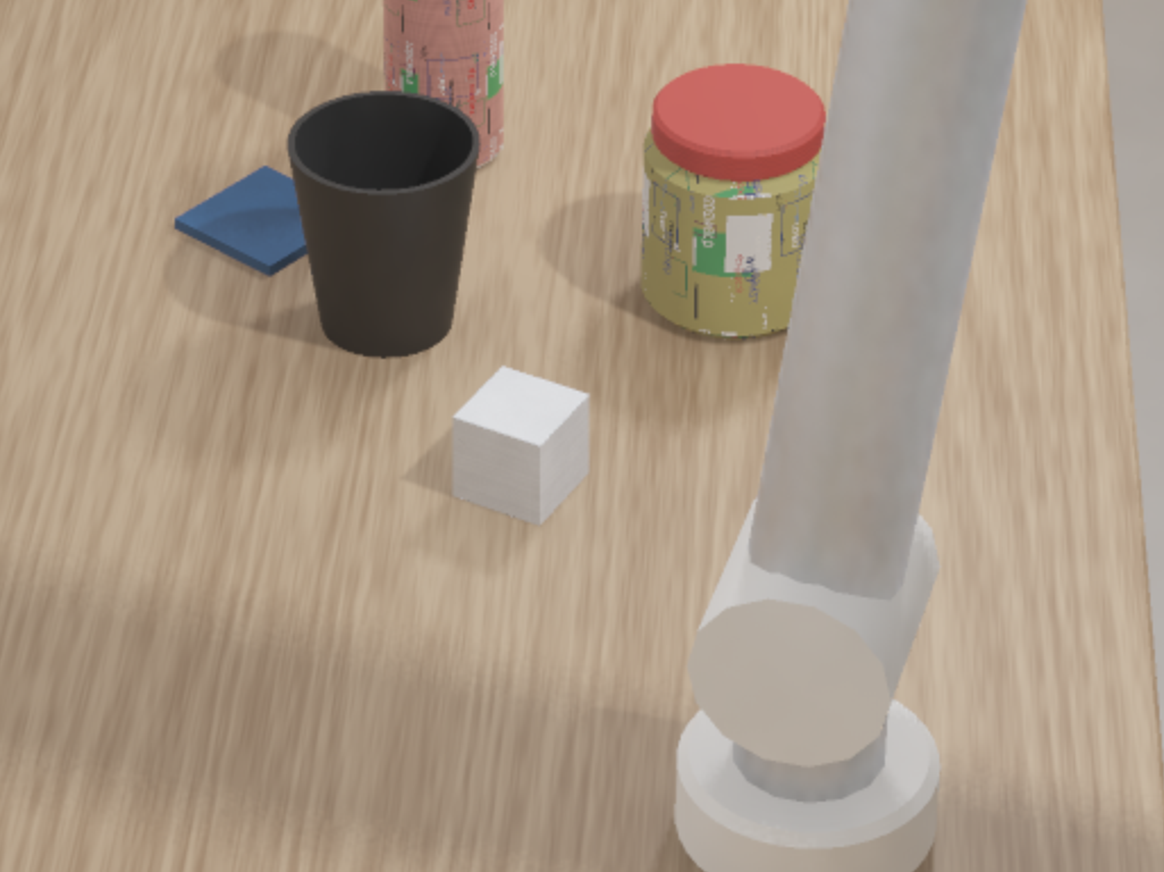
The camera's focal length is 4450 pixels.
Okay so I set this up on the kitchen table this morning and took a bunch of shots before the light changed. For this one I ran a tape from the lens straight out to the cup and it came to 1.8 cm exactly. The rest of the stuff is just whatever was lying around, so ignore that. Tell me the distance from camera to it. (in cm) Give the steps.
1.8 cm can't be right, so I'll go by the picture.
Real span ≈ 6.7 cm
Edges: (302, 224), (466, 224)
Span in the image = 466 - 302 = 164 px
Distance = focal length · real span / span in the image = 4450 · 6.7 / 164 = 181.8 cm
